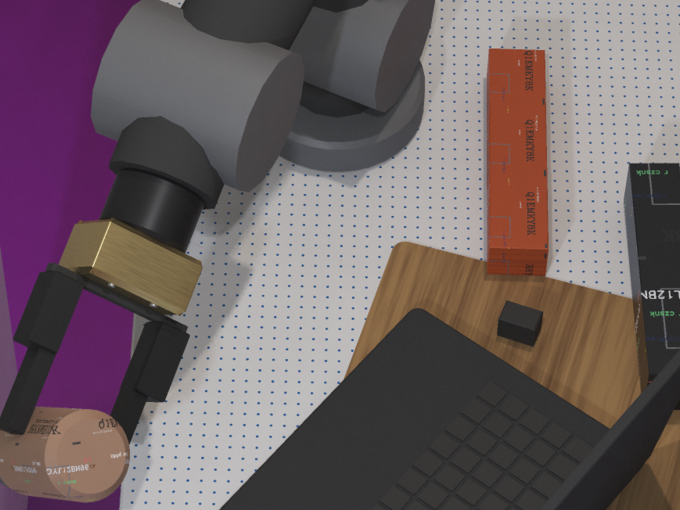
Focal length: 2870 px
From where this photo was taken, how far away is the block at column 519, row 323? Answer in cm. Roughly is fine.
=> The z-distance from the camera to the block at column 519, row 323 is 209 centimeters.
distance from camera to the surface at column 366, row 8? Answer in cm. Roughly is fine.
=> The camera is separated from the surface at column 366, row 8 by 210 centimeters.
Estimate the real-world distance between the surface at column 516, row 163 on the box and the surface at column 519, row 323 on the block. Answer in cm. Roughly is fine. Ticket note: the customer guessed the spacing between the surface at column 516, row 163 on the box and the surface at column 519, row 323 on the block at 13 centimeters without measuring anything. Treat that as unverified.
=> The 3D distance between the surface at column 516, row 163 on the box and the surface at column 519, row 323 on the block comes to 14 centimeters.
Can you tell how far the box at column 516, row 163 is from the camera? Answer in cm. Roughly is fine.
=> The camera sees the box at column 516, row 163 at a depth of 216 centimeters.
